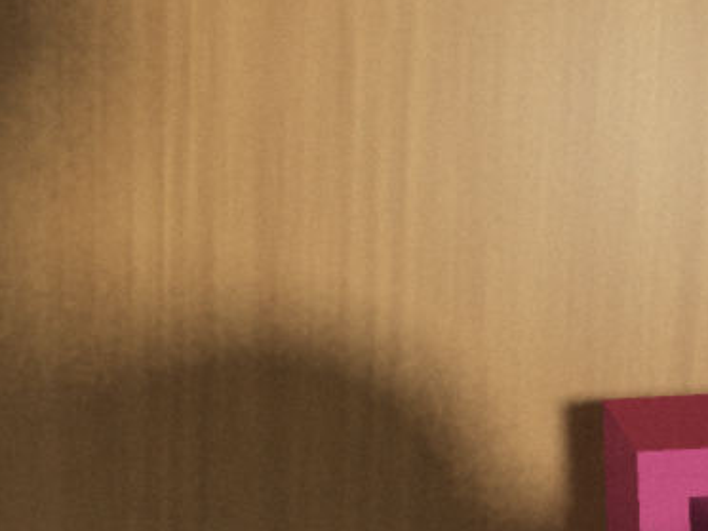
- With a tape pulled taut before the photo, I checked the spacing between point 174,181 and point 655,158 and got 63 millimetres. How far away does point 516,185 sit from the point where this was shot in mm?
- 156 millimetres
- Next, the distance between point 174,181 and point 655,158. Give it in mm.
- 63 millimetres
